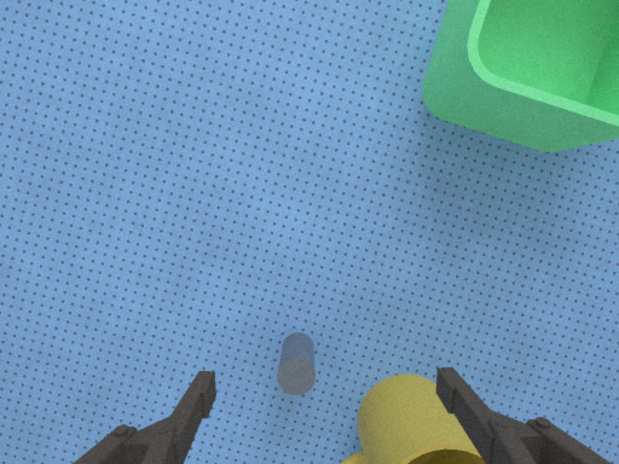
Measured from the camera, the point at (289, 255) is 289 millimeters away.
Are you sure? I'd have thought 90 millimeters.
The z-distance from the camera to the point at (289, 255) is 289 millimeters.
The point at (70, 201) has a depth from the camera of 283 millimeters.
